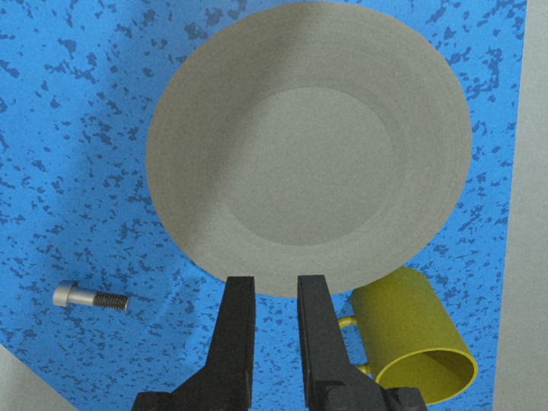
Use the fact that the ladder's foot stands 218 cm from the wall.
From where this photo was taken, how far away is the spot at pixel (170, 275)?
34.4 cm from the camera.
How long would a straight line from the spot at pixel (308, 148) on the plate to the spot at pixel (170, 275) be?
They're about 19.3 cm apart.
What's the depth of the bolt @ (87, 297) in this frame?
Its depth is about 33.3 cm.
